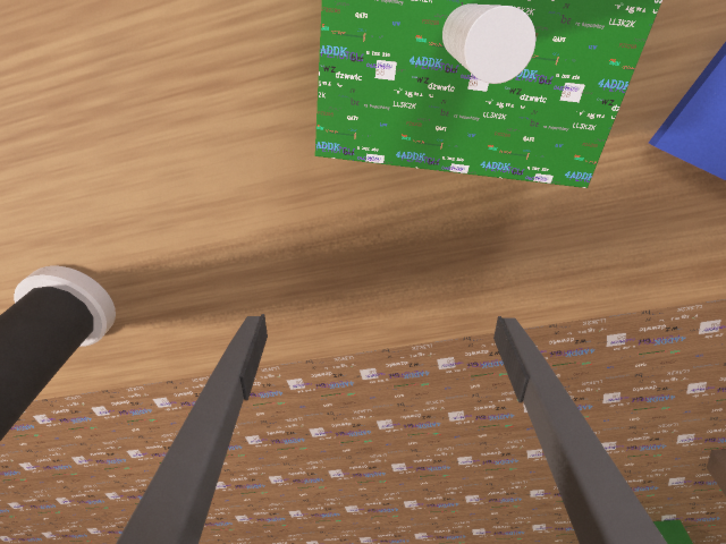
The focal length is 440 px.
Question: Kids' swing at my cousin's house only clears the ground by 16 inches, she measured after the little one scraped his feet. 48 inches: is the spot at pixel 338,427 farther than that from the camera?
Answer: Yes

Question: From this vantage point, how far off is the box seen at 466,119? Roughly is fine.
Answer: Roughly 10 inches

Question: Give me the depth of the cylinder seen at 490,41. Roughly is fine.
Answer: Roughly 6 inches

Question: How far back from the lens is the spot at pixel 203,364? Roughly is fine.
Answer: Roughly 19 inches

